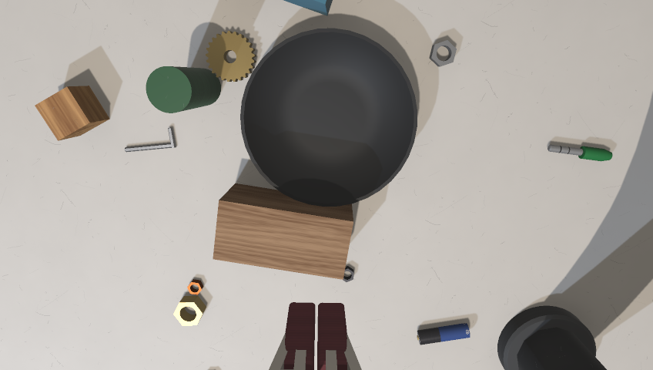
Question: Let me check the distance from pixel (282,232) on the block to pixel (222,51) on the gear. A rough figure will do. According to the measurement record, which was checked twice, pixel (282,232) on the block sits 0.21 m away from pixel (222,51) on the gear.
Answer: 0.21 m

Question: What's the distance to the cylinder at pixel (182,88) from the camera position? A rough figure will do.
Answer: about 0.41 m

